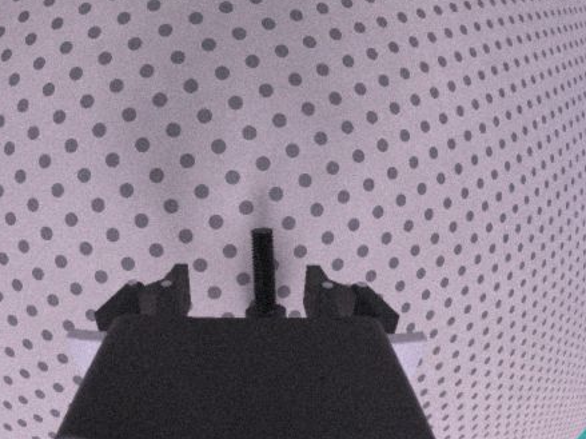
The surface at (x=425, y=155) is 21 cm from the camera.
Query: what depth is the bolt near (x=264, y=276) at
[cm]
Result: The camera is 17.4 cm from the bolt near (x=264, y=276).
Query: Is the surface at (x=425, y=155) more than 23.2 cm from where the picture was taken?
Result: no
